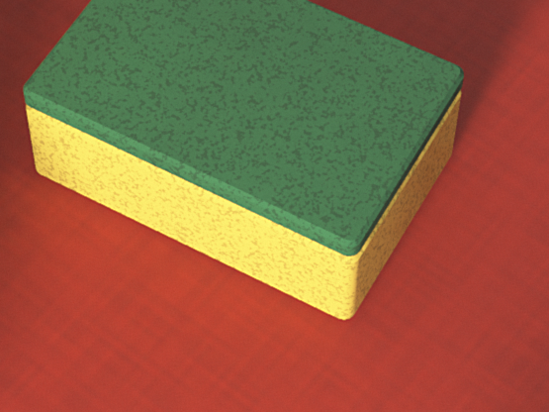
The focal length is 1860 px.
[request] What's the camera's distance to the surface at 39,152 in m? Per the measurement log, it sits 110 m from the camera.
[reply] That 110 m doesn't fit this picture. I'd estimate 0.45 m.
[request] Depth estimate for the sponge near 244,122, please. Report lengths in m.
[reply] approximately 0.42 m
